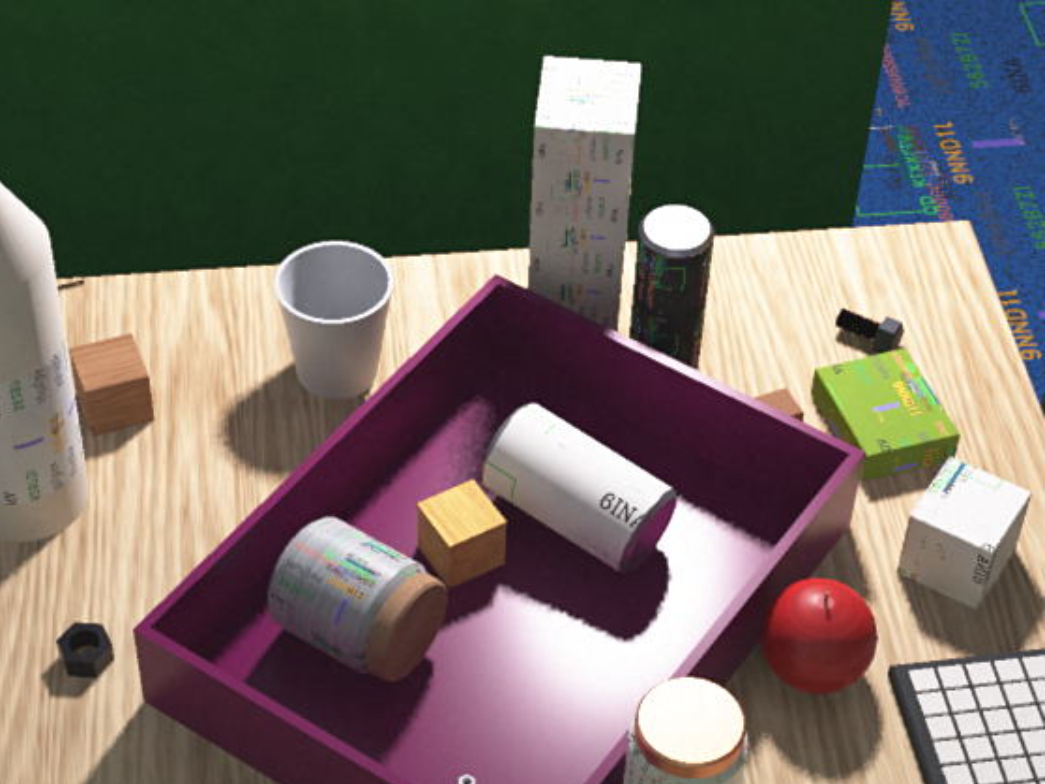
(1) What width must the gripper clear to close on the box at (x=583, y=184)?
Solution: 0.07 m.
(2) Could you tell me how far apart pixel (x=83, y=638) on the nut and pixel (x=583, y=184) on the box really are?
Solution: 0.46 m.
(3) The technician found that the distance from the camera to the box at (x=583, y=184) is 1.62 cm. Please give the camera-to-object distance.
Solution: About 1.62 m, going by the photo. Is 1.62 cm a typo?
